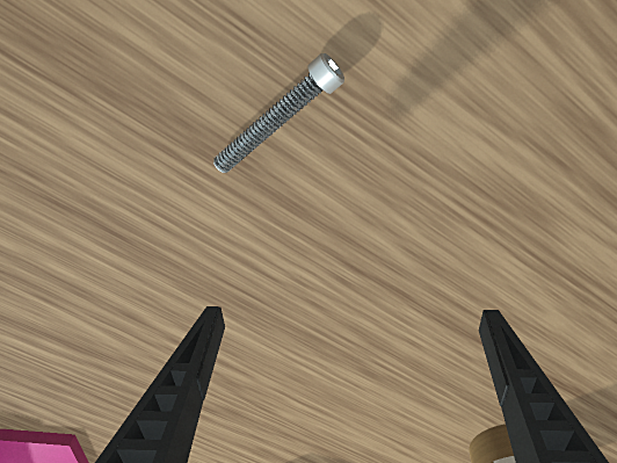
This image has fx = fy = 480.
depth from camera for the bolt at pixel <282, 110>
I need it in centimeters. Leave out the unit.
12.8
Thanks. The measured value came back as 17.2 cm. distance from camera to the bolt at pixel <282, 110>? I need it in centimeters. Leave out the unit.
17.2
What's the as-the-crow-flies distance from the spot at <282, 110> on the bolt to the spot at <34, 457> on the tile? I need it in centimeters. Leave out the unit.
32.6
